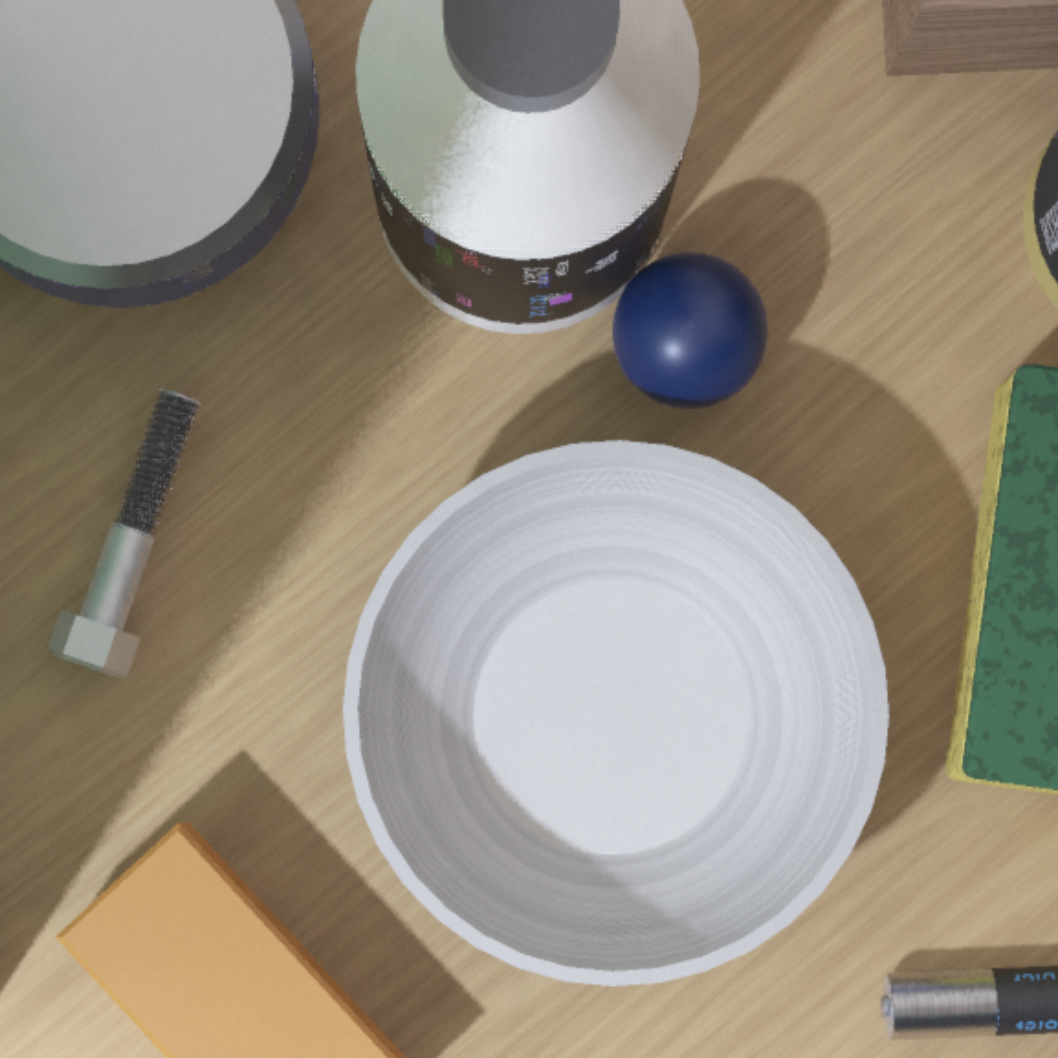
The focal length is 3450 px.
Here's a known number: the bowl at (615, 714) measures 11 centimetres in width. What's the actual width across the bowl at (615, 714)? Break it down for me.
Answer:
True span = 11.0 cm (given)
There's nothing to calculate: the width is 11.0 cm.
